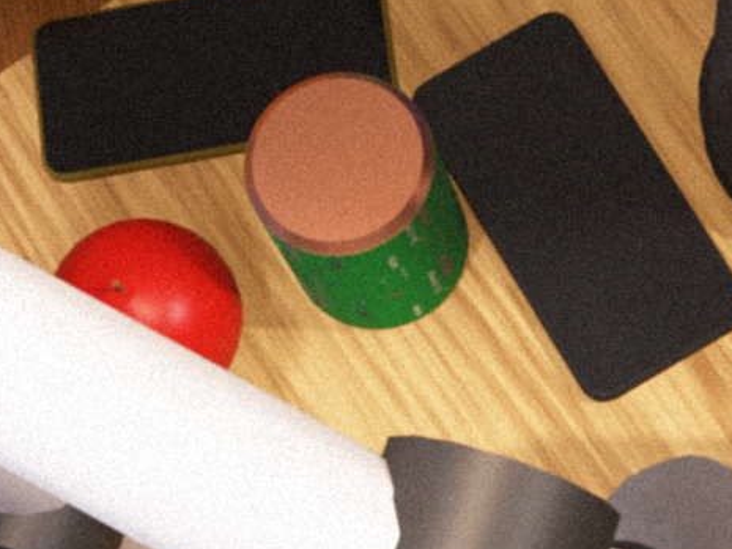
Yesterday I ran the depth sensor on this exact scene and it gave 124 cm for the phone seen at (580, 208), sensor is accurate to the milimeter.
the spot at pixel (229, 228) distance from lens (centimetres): 127
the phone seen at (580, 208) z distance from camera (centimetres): 124
